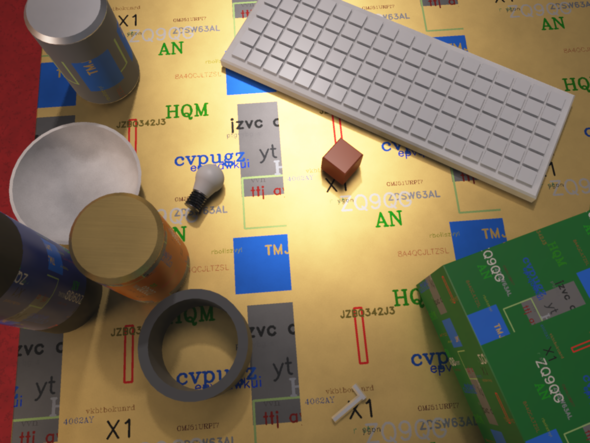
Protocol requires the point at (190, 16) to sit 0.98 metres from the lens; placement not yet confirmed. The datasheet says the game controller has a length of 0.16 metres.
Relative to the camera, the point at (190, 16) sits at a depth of 0.58 metres.
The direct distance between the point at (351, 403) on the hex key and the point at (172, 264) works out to 0.201 metres.
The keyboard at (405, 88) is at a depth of 0.535 metres.
